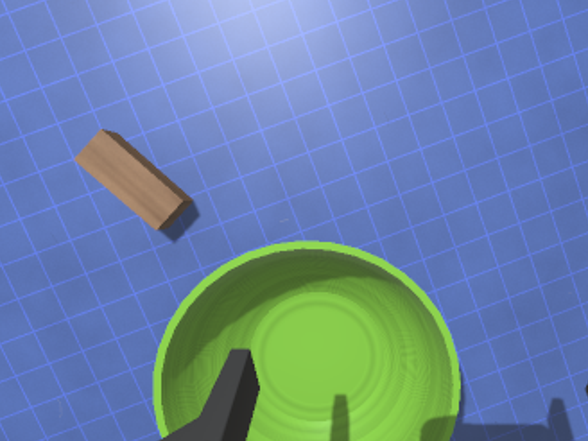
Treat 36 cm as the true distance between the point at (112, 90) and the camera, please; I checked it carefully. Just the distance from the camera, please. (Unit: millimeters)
360 mm
